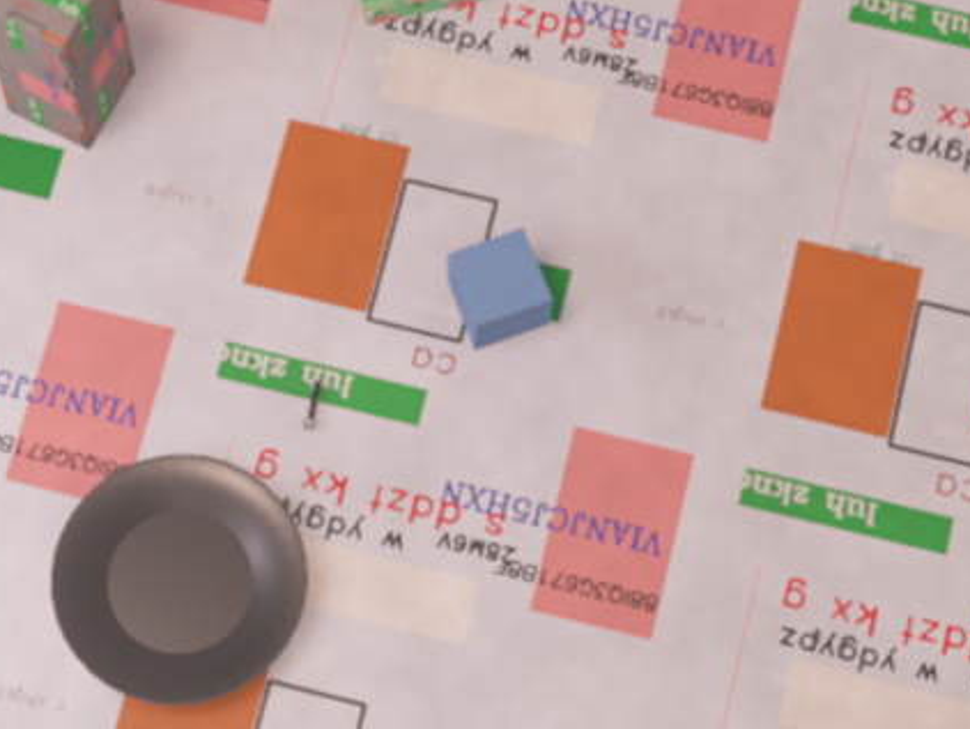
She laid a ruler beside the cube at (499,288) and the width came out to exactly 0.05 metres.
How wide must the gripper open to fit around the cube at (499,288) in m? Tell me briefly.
According to the information above, 0.05 metres.
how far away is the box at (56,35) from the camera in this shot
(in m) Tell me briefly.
It's 1.87 metres away.
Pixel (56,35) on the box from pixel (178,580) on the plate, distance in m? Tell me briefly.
It comes to 0.32 metres.
